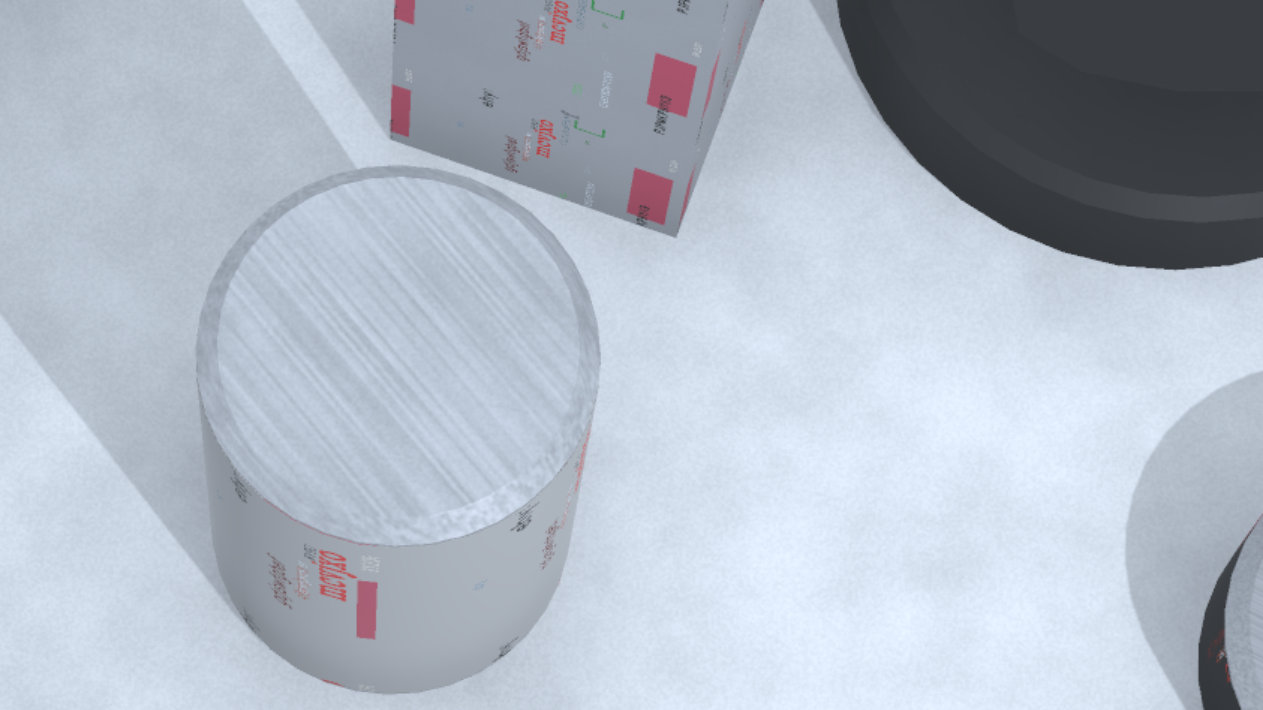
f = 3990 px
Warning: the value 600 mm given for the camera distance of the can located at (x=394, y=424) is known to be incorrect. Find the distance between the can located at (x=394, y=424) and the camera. 720 mm
